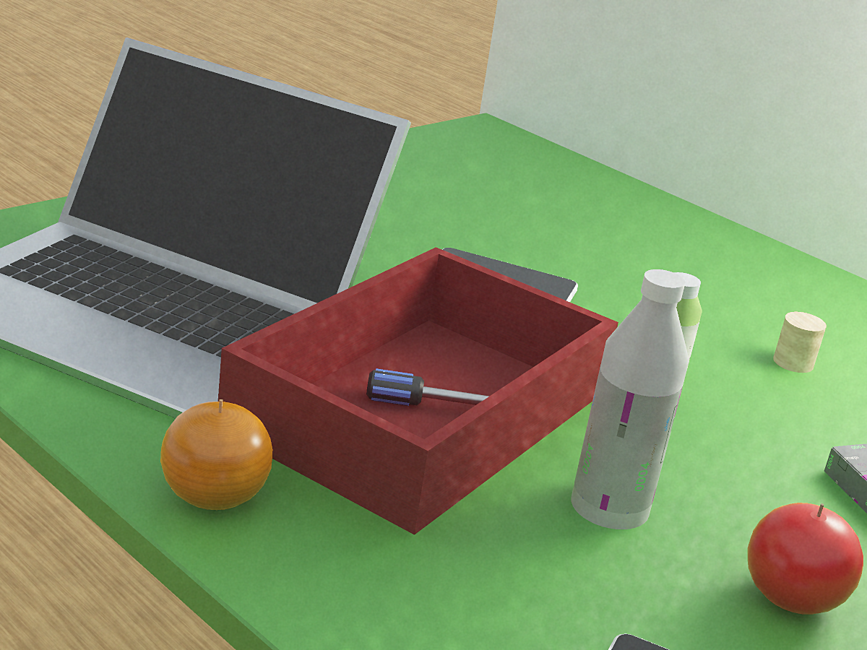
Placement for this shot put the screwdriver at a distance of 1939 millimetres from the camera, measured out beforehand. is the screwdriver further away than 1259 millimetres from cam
yes
